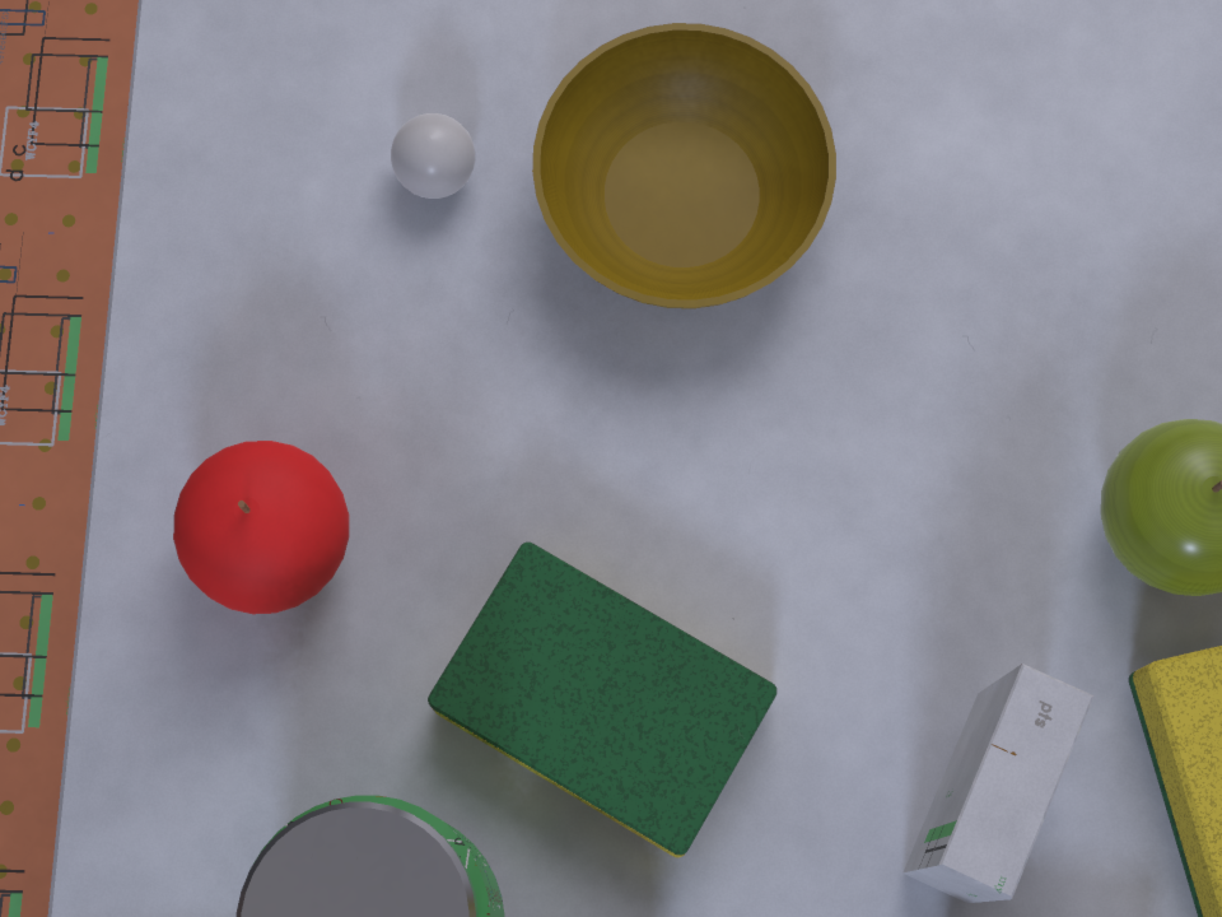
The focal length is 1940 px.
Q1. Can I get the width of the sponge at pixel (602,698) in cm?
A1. 7.2 centimetres.

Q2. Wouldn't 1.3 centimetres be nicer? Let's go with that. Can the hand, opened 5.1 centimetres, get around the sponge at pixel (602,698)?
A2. No.

